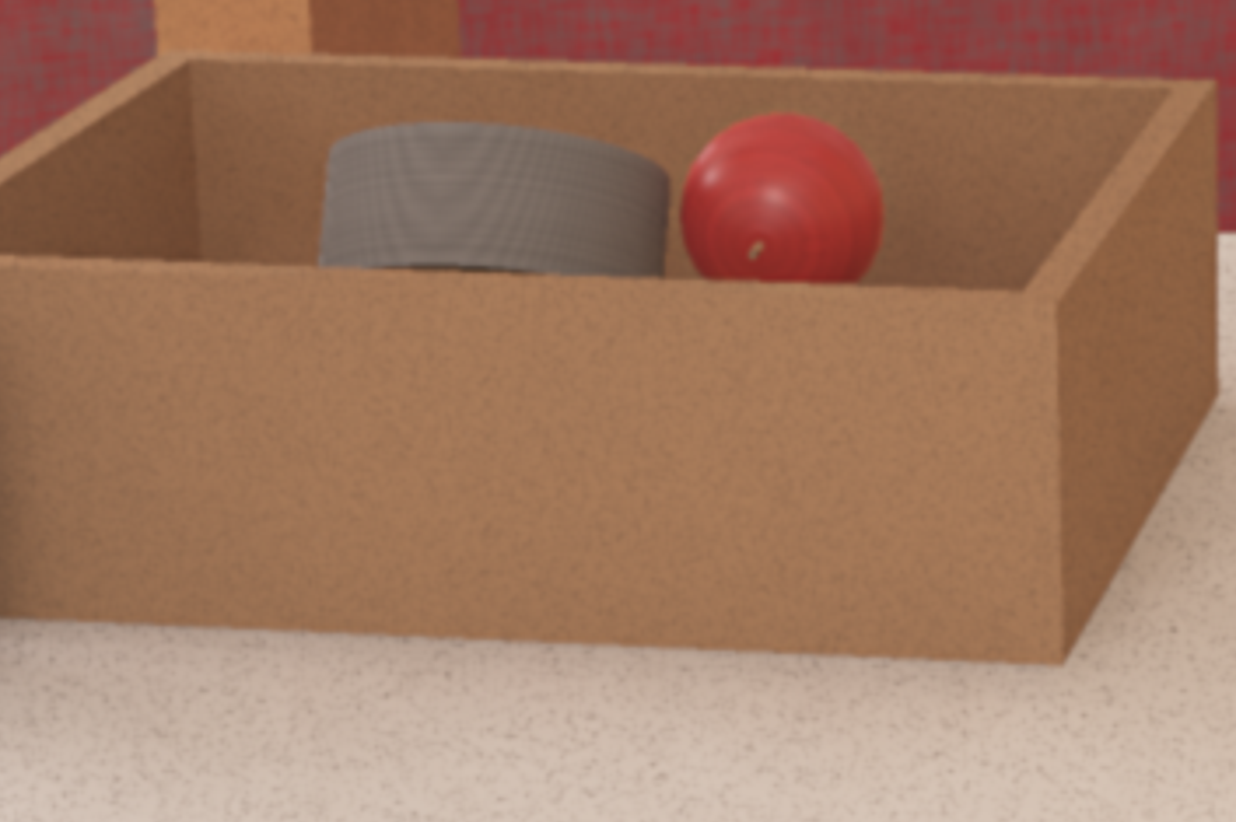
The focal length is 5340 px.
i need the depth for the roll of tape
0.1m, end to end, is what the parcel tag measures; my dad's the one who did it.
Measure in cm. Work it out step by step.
Actual size ≈ 11.2 cm
Endpoints: (325, 192), (668, 204)
Size in pixels = √((668 - 325)² + (204 - 192)²) = 343 px
Distance from the camera = focal length × actual size / size in pixels = 5340 × 11.2 / 343 = 174.4 cm
